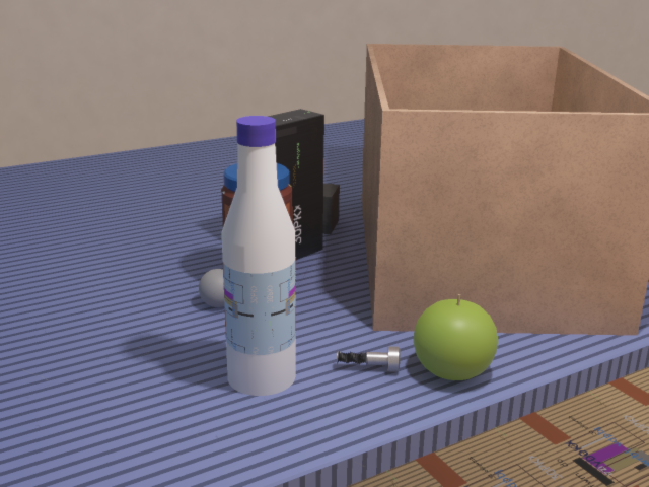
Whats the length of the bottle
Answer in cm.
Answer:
23.5 centimetres
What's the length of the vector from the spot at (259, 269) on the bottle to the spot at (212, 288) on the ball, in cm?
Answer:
18.2 centimetres
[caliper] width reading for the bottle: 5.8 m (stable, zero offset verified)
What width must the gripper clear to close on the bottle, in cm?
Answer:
Roughly 5.8 centimetres. The 5.8 m figure must have the wrong number or unit.
